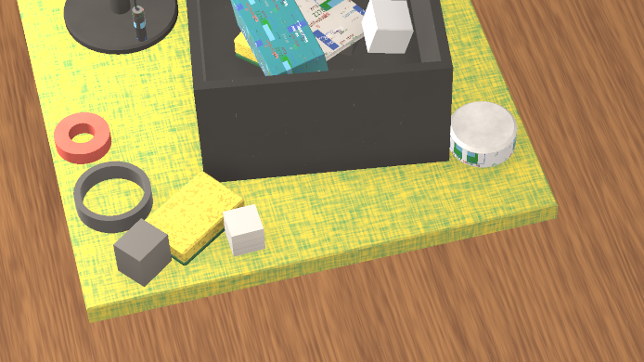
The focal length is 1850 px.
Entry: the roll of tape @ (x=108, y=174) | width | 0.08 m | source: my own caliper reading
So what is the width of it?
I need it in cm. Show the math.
True size ≈ 8.0 cm (from the question)
No estimate is needed, so the answer is 8.0 cm.
